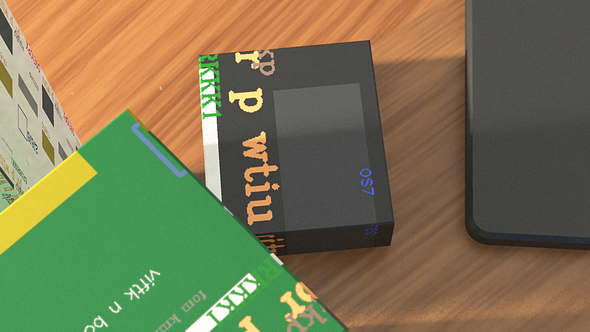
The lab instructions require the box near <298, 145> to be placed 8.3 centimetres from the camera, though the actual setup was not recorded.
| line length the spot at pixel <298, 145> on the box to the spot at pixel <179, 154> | 6 centimetres |
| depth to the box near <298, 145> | 40.9 centimetres |
